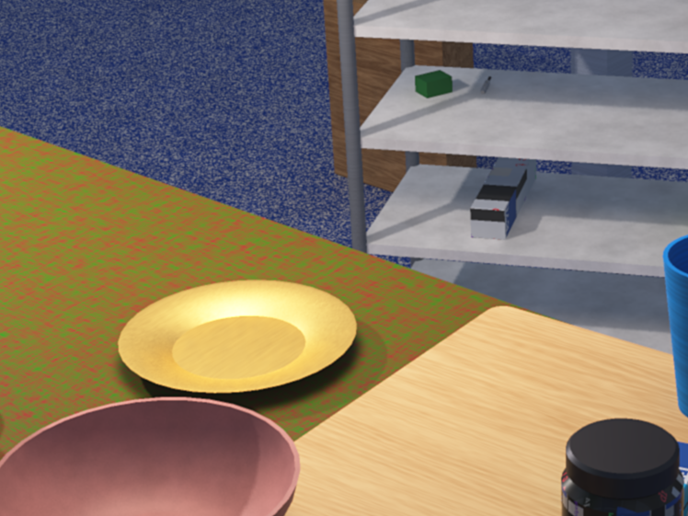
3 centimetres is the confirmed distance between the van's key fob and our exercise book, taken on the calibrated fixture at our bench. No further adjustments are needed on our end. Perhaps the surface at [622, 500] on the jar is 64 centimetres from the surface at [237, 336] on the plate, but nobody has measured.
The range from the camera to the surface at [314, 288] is 137.5 centimetres.
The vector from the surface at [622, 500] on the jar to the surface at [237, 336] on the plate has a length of 46.9 centimetres.
